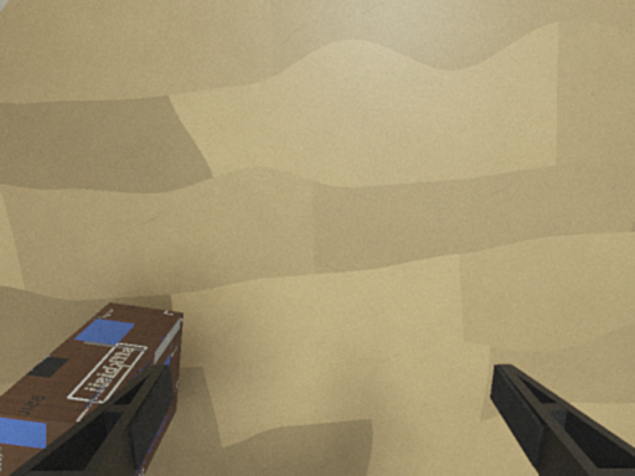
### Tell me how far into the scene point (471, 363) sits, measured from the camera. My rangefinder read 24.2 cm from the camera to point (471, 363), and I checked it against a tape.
24.2 cm.

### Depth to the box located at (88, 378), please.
Around 17 cm.

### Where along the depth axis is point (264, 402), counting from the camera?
Around 24.9 cm.

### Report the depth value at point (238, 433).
Around 25.5 cm.

